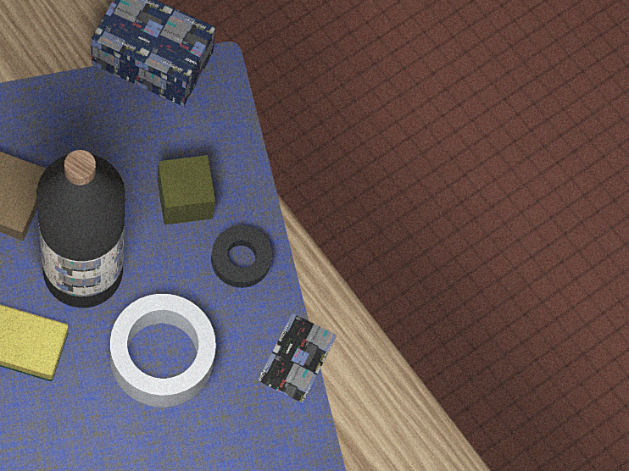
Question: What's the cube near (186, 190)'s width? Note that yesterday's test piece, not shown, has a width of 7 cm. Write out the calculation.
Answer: Depth ≈ 221.5 cm
Edge pixels: (159, 193), (212, 186)
Apparent span = sqrt((212 - 159)^2 + (193 - 186)^2) = 53 px
Focal length ≈ 2040 px
Actual span = depth * apparent span / focal length = 221.5 * 53 / 2040 = 5.8 cm
